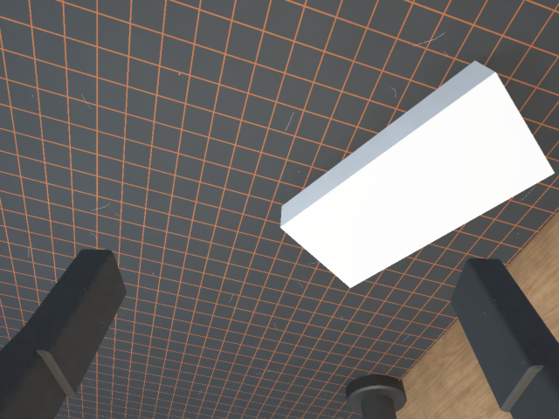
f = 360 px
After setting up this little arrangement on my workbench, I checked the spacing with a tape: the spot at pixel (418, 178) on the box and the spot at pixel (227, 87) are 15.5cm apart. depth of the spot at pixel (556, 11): ~22.5cm
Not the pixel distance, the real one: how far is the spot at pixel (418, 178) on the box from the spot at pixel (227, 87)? 15.5cm
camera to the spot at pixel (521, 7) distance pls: ~22.5cm
